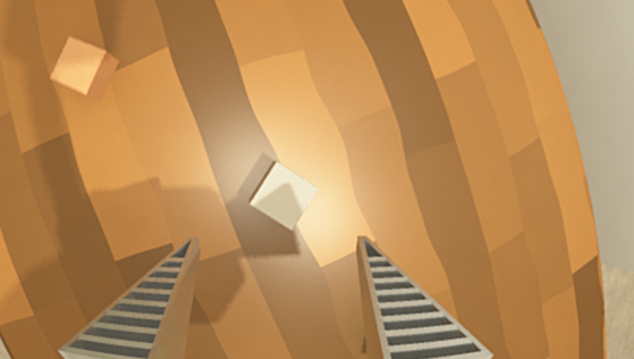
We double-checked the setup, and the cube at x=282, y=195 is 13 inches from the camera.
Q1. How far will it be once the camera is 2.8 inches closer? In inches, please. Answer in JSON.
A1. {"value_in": 10.2}

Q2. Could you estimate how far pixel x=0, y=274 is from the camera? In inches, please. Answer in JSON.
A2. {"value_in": 12.6}

